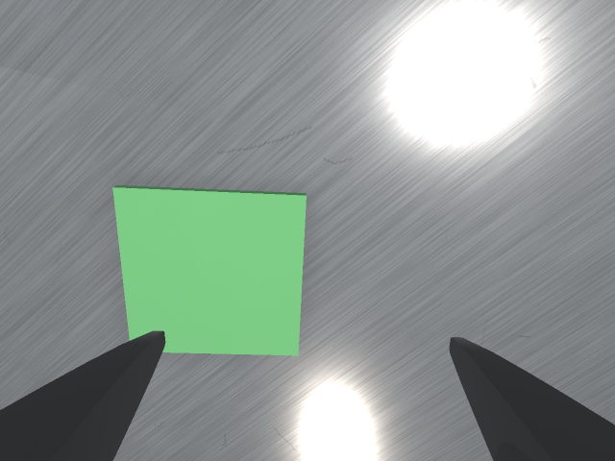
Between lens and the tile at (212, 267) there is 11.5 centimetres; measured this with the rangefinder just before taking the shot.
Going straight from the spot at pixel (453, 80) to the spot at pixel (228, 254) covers 7.7 centimetres.
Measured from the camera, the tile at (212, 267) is 11.5 centimetres away.
